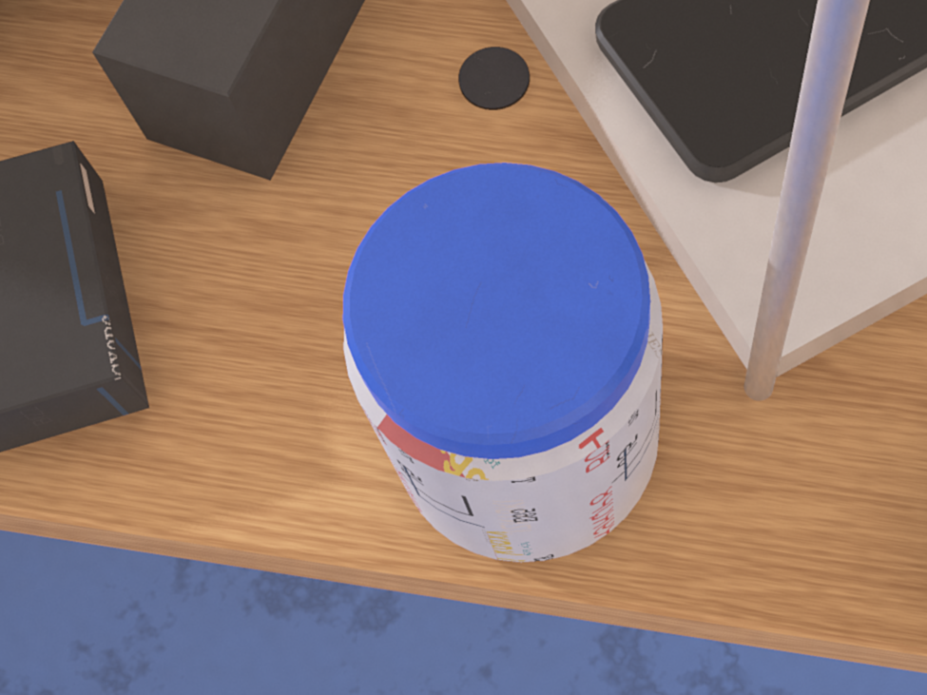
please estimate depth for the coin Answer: Around 49.2 cm.
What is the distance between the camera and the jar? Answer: Around 33.6 cm.
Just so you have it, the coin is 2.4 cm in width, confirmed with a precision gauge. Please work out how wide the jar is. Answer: Around 7.6 cm.
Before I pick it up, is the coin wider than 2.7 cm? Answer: Nope.
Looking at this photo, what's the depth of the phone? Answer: Around 47 cm.
